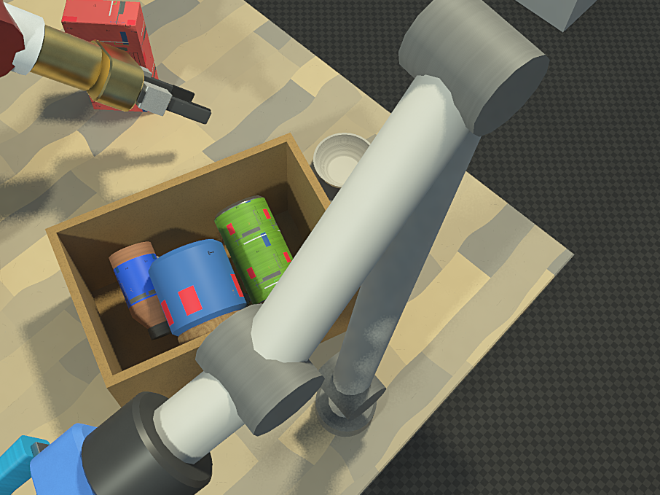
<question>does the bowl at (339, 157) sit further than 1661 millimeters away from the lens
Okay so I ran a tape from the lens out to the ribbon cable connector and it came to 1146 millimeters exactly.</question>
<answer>No.</answer>
